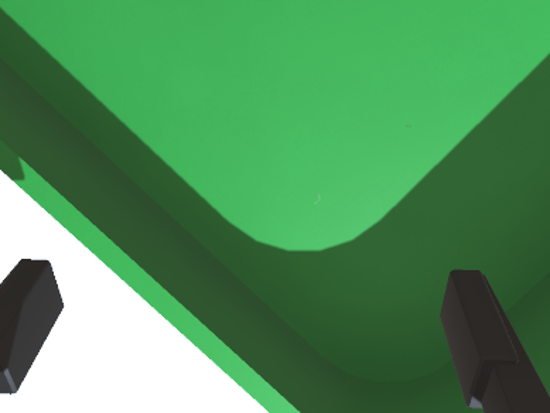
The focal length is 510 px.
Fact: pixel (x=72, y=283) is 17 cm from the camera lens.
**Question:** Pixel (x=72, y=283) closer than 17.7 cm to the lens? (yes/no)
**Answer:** Yes

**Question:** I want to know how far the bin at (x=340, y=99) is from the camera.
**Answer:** The distance from the camera to the bin at (x=340, y=99) is 15.2 cm.

